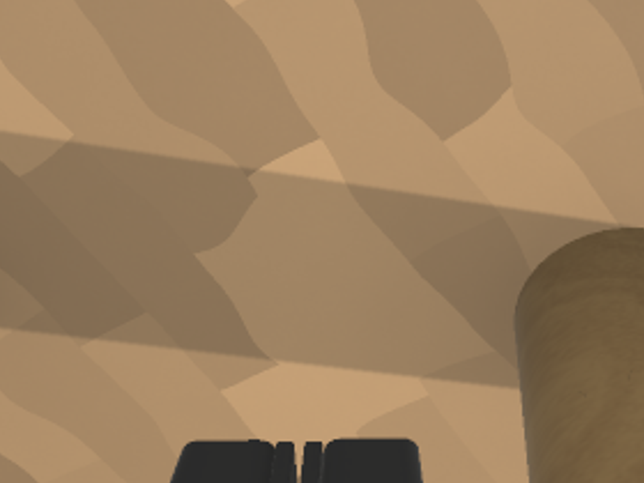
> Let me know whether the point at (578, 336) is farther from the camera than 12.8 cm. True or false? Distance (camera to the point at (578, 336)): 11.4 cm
False
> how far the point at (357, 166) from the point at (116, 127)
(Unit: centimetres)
I get 2.8 cm.
